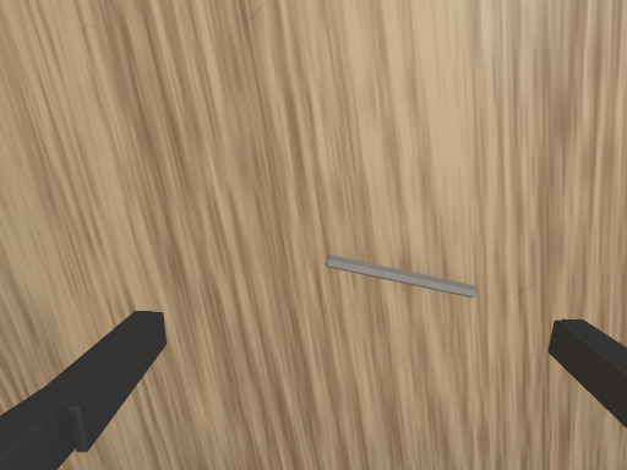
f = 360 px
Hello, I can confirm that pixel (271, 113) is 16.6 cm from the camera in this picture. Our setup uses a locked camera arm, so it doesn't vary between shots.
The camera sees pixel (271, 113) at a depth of 16.6 cm.
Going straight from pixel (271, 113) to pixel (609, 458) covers 26.5 cm.
